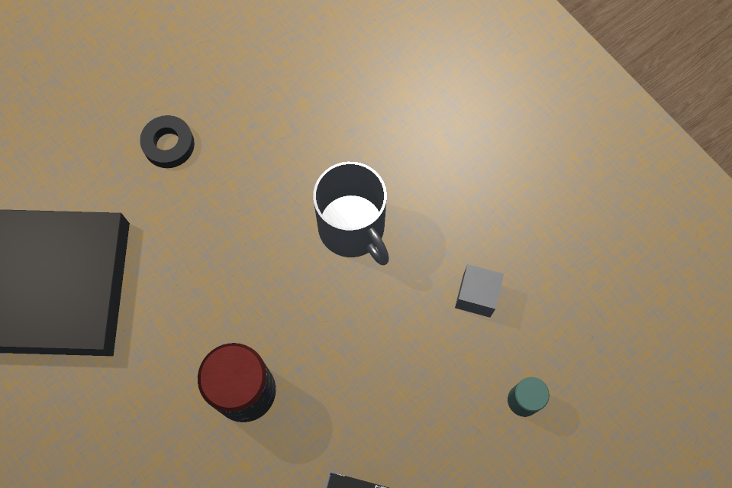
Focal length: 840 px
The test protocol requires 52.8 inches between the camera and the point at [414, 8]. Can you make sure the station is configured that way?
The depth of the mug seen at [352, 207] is 42 inches.
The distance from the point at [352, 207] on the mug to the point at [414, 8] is 12.1 inches.
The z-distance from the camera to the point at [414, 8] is 45.8 inches.
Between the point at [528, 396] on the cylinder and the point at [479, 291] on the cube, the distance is 5.3 inches.
